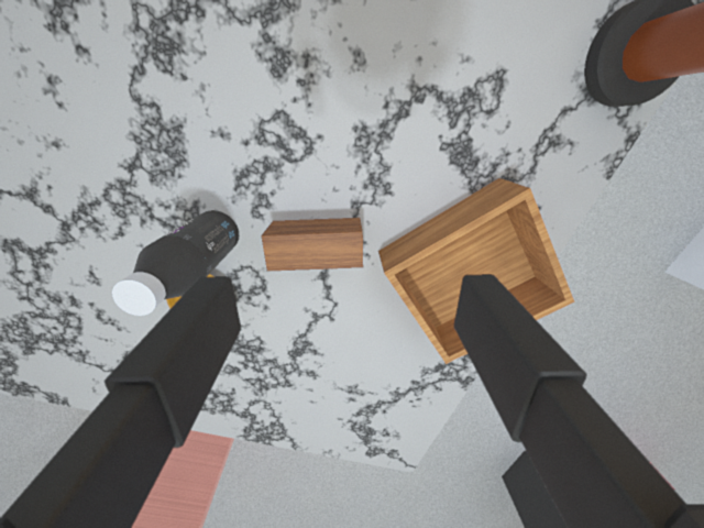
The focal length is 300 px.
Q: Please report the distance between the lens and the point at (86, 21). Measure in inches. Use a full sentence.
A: The camera is separated from the point at (86, 21) by 10.7 inches.
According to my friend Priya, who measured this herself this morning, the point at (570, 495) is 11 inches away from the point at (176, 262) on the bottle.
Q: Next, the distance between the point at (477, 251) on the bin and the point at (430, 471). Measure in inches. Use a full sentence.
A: Between the point at (477, 251) on the bin and the point at (430, 471), the distance is 94.2 inches.
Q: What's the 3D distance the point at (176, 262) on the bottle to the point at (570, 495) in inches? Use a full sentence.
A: A string stretched from the point at (176, 262) on the bottle to the point at (570, 495) would measure 11 inches.
